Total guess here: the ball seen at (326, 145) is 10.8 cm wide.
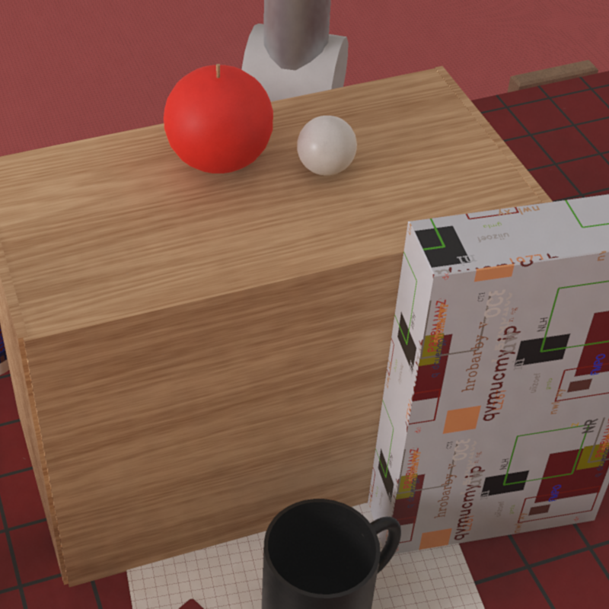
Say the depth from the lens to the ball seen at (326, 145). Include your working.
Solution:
Physical span ≈ 4.2 cm
Edges: (297, 145), (356, 145)
Apparent span = 356 − 297 = 59 px
Focal length ≈ 1180 px
Distance from the camera = focal length × physical span / apparent span = 1180 × 4.2 / 59 = 84.0 cm
